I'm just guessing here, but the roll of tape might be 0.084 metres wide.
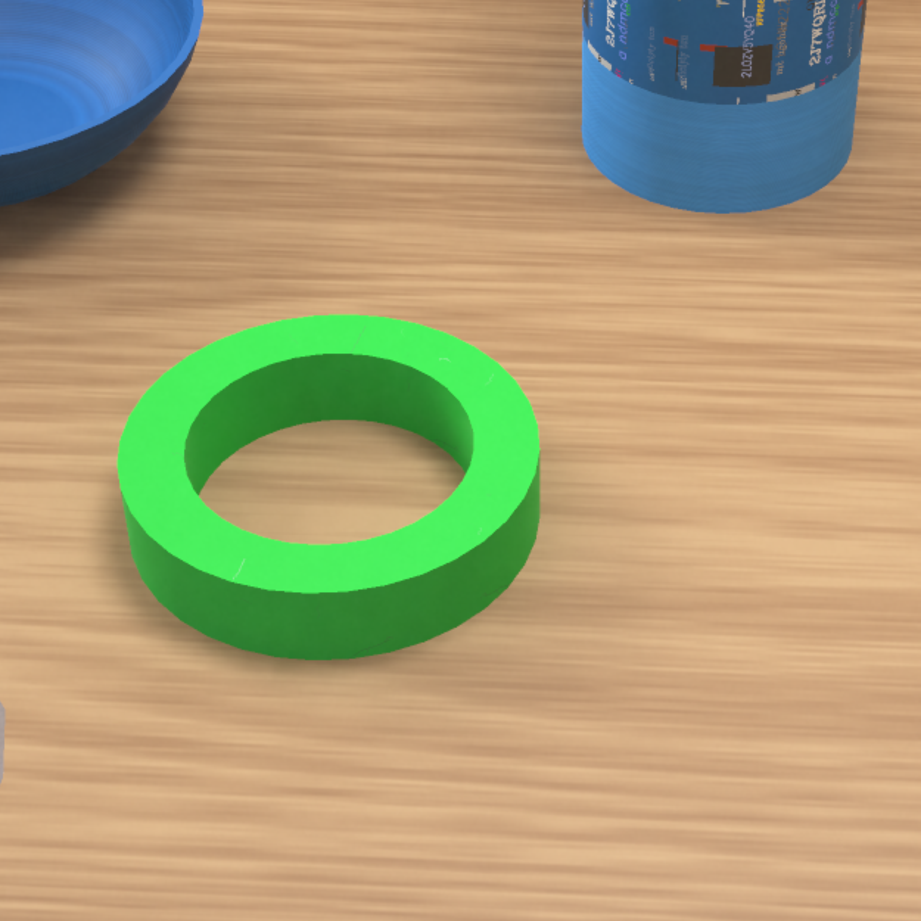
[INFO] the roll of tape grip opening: 0.107 metres
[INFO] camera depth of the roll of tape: 0.59 metres
